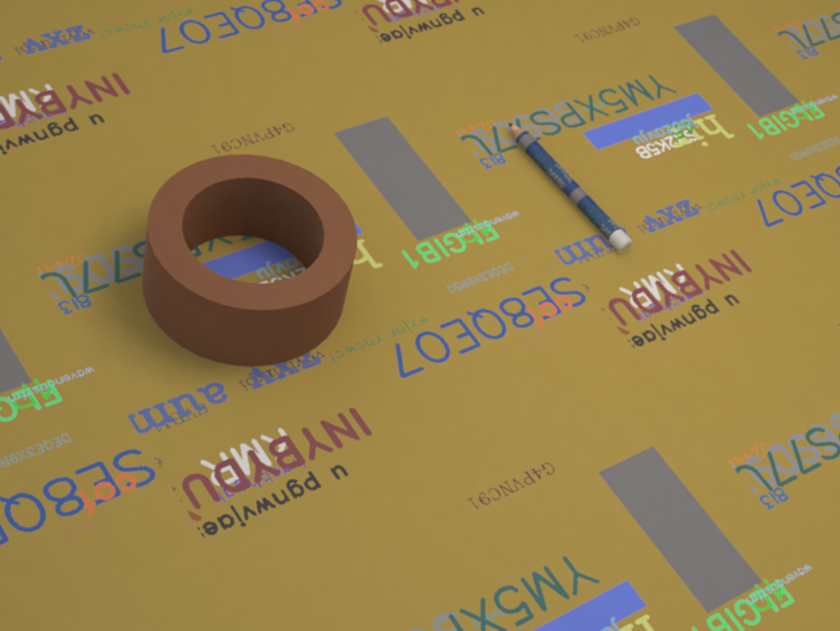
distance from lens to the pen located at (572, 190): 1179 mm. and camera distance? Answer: Using the given value, 1179 mm.
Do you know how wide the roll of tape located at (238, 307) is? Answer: 124 mm
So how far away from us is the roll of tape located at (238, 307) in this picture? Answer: That's 984 mm.
